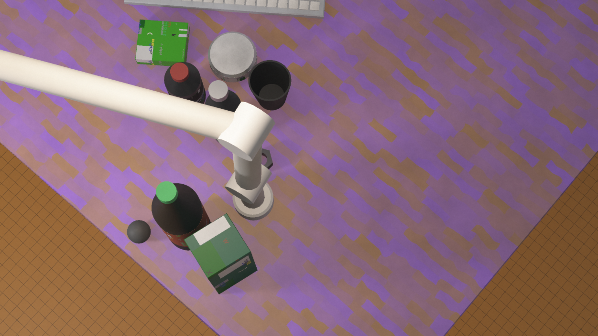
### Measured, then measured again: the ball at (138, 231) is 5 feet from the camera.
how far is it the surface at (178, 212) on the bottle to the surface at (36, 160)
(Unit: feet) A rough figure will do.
1 foot

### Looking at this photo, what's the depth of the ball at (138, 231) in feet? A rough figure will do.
5 feet

